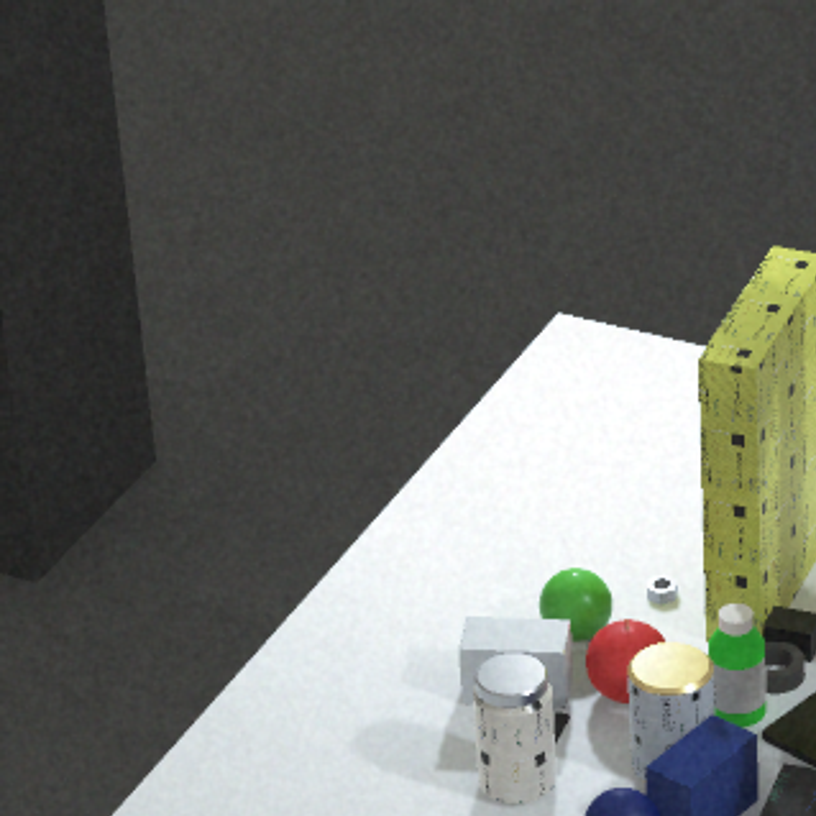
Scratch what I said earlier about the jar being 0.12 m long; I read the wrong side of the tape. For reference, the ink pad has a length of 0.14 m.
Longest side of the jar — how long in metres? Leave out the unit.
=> 0.13
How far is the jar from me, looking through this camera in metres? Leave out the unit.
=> 3.93
